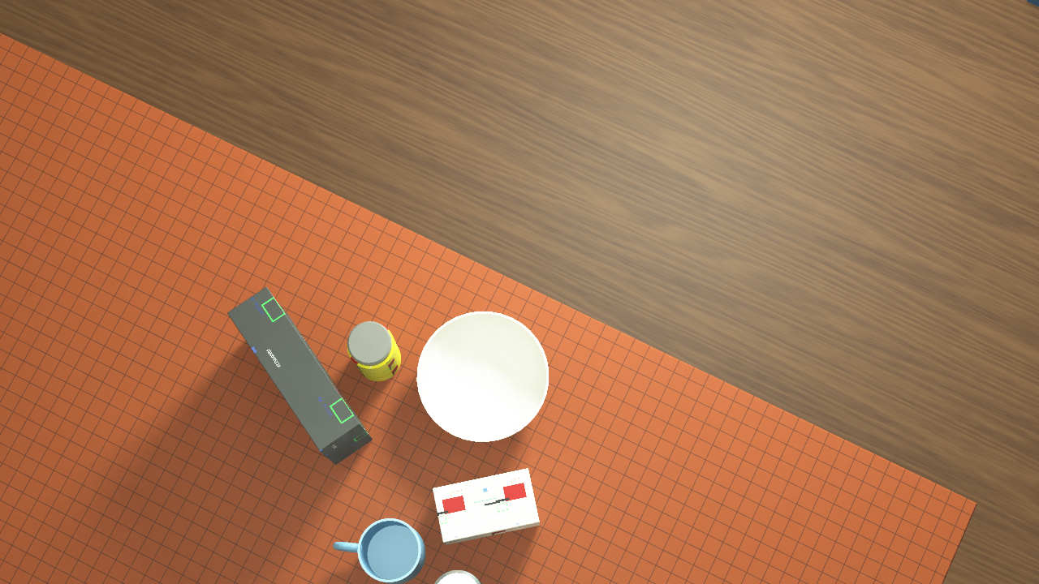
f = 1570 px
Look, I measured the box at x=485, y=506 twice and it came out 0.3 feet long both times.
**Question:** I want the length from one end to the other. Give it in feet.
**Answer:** 0.3 feet

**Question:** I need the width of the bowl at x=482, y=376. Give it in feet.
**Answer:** 0.4 feet

